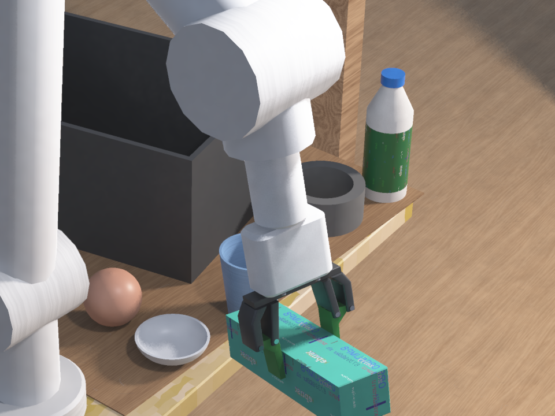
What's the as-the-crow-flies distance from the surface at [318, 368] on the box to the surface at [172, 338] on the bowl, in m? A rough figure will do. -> I get 0.5 m.
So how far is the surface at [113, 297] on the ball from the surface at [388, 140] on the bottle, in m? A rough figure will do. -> Somewhere around 0.4 m.
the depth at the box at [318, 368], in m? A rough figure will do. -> It's roughly 1.3 m from the lens.
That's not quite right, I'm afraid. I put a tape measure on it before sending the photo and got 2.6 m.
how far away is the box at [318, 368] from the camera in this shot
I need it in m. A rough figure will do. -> That's 2.6 m.
